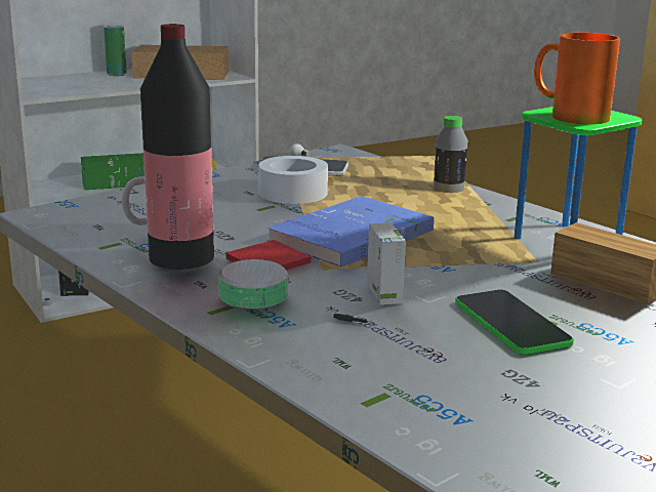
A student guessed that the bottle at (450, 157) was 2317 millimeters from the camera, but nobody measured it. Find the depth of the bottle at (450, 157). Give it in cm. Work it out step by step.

Physical size ≈ 4.9 cm
Edge pixels: (436, 153), (465, 155)
Apparent size = √((465 - 436)² + (155 - 153)²) = 29 px
Focal length ≈ 960 px
Distance = focal length × physical size / apparent size = 960 × 4.9 / 29 = 162.2 cm
